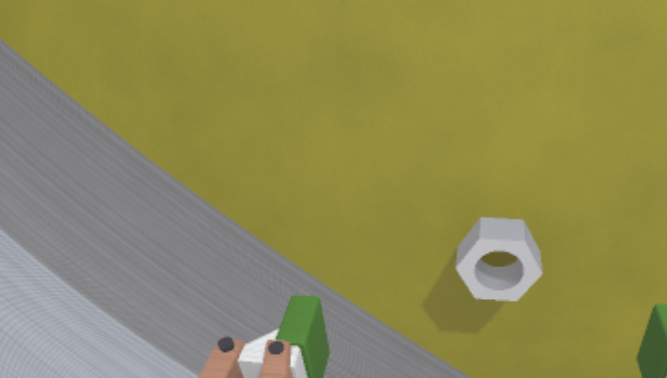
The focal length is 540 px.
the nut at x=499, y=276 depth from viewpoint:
7.1 inches.
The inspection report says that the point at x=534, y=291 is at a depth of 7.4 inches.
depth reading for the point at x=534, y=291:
7.4 inches.
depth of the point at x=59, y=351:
16.3 inches.
